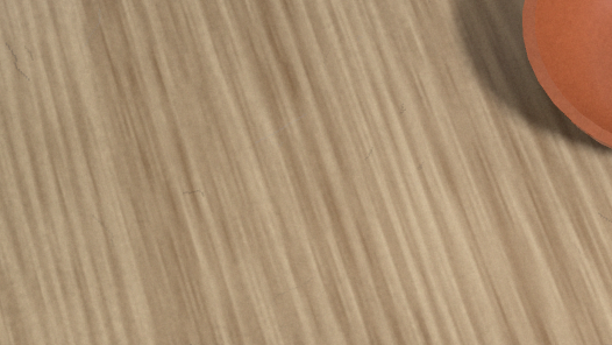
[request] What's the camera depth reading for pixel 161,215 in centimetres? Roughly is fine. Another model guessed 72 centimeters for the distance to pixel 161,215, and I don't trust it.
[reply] Around 55 centimeters.
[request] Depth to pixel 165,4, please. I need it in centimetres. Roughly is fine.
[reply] 58 centimeters from the camera.
